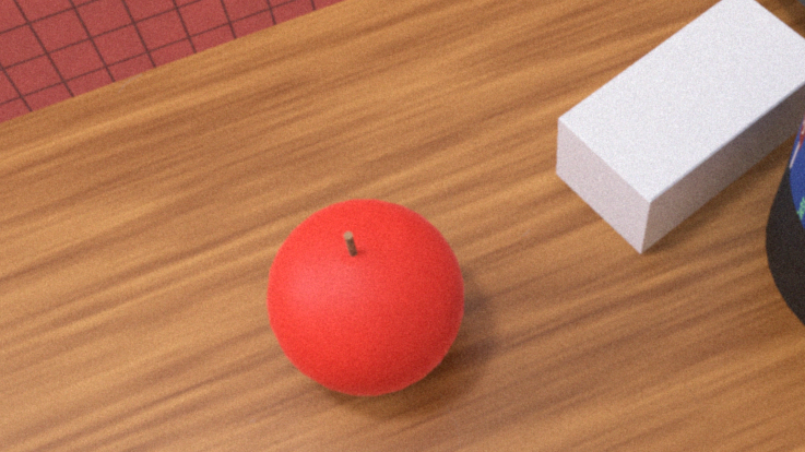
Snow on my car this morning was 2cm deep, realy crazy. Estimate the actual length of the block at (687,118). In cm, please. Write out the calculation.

Distance from the camera ≈ 36.7 cm
Endpoints: (583, 198), (795, 33)
Span in pixels = √((795 - 583)² + (198 - 33)²) = 269 px
Focal length ≈ 1100 px
Physical span = distance from the camera · span in pixels / focal length = 36.7 · 269 / 1100 = 9.0 cm
